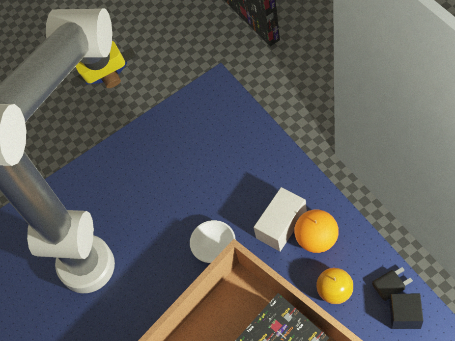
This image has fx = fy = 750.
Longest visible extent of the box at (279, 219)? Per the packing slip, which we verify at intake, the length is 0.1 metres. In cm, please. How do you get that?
True span ≈ 10.0 cm (your figure)
Answer: 10.0 cm
